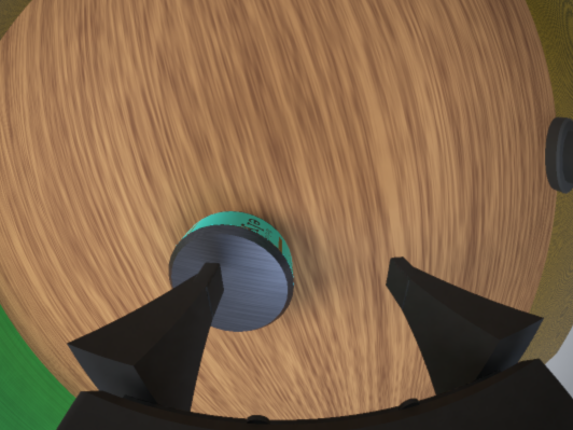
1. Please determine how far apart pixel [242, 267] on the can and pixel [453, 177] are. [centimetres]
Measured point to point, pixel [242, 267] on the can and pixel [453, 177] are 17.3 centimeters apart.
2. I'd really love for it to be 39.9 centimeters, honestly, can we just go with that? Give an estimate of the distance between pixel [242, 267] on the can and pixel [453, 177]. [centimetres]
Measured point to point, pixel [242, 267] on the can and pixel [453, 177] are 17.3 centimeters apart.
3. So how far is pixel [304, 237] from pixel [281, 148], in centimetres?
The direct distance between pixel [304, 237] and pixel [281, 148] works out to 6.5 centimeters.
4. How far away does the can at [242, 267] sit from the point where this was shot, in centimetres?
Along the camera's viewing axis, the can at [242, 267] is 14 centimeters out.
